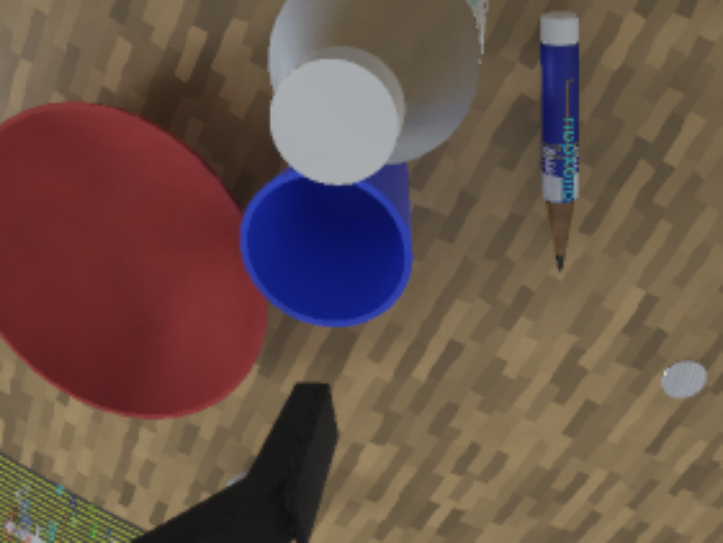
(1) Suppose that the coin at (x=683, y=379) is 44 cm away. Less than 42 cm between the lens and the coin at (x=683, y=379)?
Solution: No.
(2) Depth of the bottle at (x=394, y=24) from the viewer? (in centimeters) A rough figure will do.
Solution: 21 cm.
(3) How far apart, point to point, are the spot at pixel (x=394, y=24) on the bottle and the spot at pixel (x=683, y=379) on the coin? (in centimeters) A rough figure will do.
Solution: Straight line: 32 cm.
